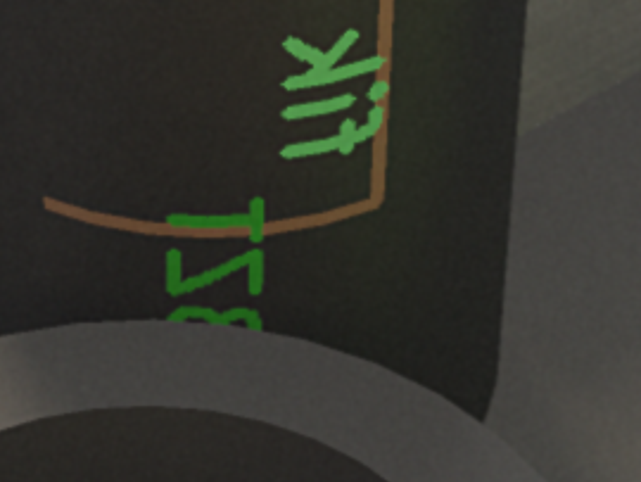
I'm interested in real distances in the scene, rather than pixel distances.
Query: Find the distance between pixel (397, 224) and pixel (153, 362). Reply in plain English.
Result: Approximately 3.4 centimeters.
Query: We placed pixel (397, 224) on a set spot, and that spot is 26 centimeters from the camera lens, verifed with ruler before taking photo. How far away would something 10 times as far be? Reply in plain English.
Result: That comes to 260 centimeters.
